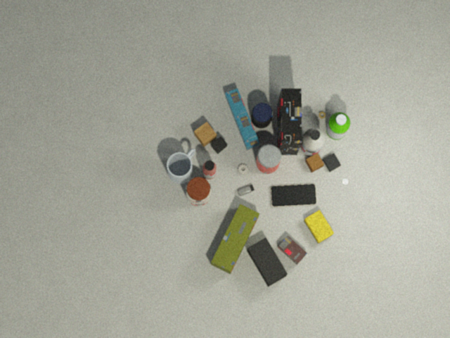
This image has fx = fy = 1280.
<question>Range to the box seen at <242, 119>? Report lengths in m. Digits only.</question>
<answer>4.02</answer>
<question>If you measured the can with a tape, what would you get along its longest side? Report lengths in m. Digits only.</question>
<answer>0.1</answer>
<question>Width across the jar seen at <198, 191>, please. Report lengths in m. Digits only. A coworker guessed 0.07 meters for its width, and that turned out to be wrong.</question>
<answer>0.08</answer>
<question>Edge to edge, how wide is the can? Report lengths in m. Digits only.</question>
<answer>0.07</answer>
